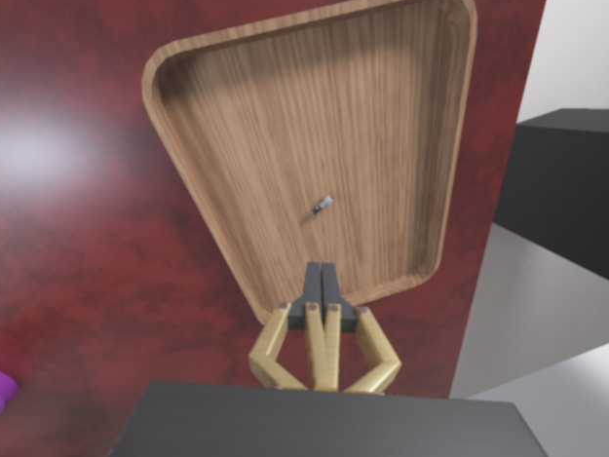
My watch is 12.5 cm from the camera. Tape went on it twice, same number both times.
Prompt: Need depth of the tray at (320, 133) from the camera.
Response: Approx. 18.7 cm

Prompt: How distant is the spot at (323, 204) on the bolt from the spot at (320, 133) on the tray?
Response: Approx. 6.3 cm

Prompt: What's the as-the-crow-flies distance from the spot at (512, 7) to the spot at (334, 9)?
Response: Approx. 15.6 cm

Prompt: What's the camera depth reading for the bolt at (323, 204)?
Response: Approx. 21.2 cm

